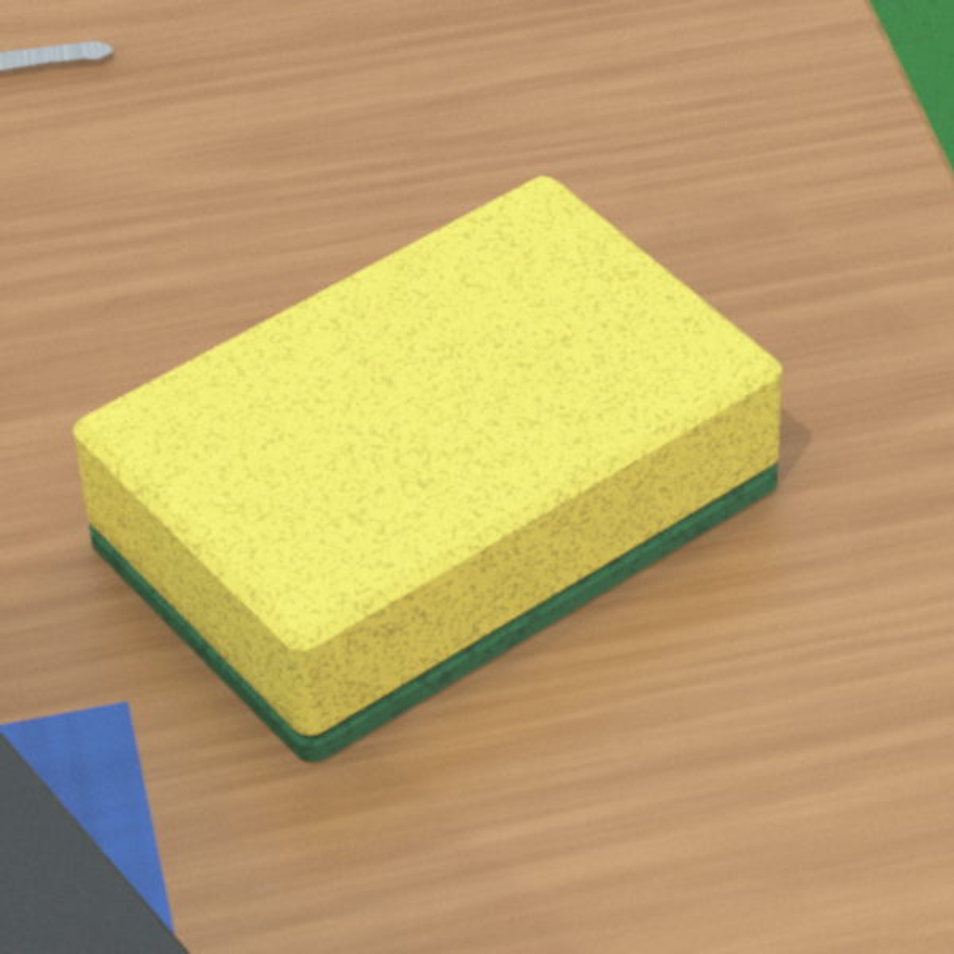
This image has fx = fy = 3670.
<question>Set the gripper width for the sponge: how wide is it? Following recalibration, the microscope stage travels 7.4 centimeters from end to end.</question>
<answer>7.3 centimeters</answer>
